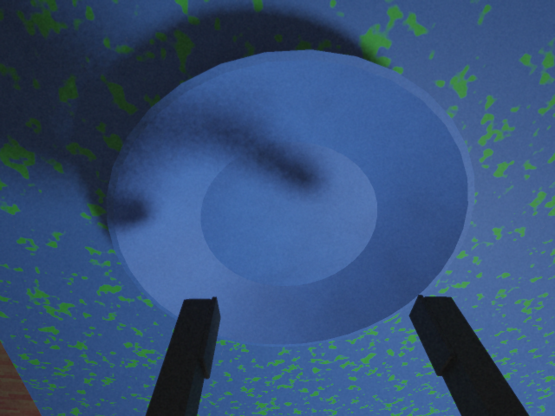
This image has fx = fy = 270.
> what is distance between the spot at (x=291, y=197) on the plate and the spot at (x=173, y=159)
roughly 6.3cm
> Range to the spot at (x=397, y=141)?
roughly 12.1cm
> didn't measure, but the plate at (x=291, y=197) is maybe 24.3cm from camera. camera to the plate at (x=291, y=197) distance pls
roughly 14.7cm
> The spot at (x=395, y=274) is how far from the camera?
roughly 16.8cm
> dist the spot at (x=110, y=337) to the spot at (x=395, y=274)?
roughly 22.6cm
